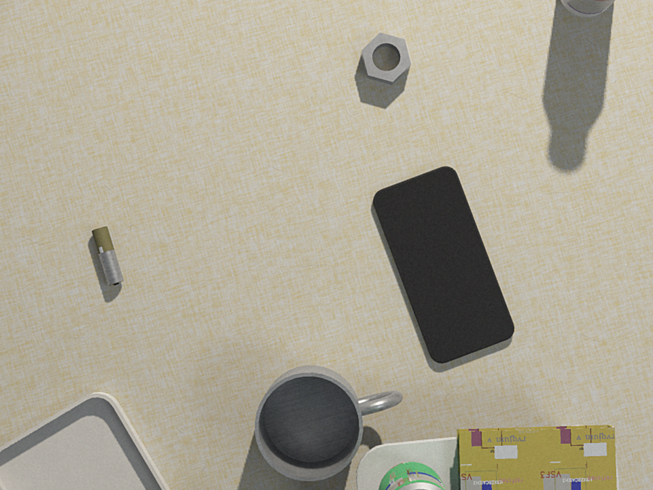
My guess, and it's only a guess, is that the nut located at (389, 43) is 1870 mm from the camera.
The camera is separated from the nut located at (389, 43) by 1278 mm.
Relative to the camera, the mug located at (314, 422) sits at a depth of 1285 mm.
